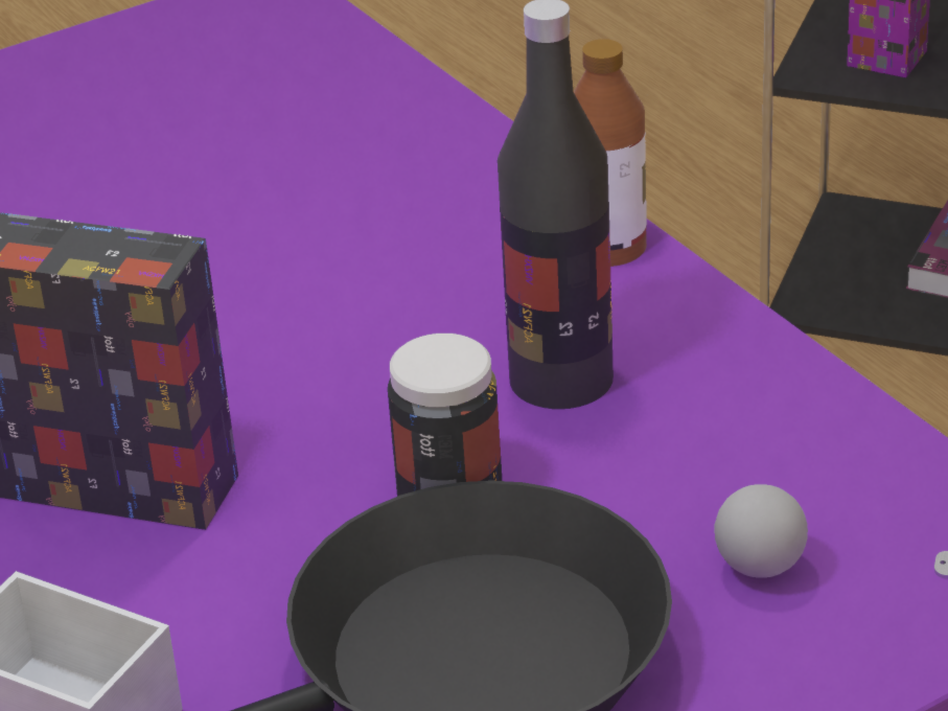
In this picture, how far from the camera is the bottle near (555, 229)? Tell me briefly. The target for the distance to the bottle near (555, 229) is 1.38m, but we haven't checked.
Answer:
The camera is 1.68m from the bottle near (555, 229).
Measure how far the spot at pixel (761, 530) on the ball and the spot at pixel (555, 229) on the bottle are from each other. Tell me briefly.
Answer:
About 0.26m.
